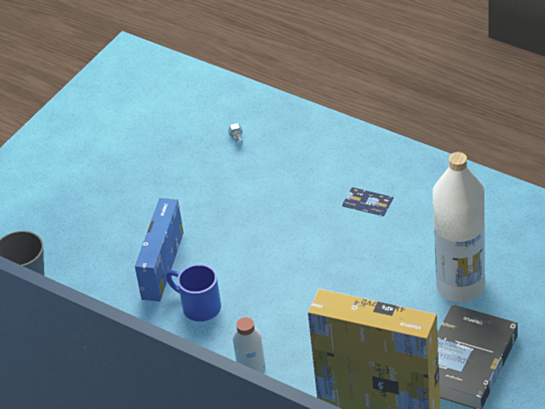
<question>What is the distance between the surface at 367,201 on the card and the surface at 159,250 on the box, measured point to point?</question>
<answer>About 0.42 m.</answer>
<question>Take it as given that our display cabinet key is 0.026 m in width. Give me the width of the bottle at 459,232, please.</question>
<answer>About 0.08 m.</answer>
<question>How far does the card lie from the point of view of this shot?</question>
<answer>About 3.53 m.</answer>
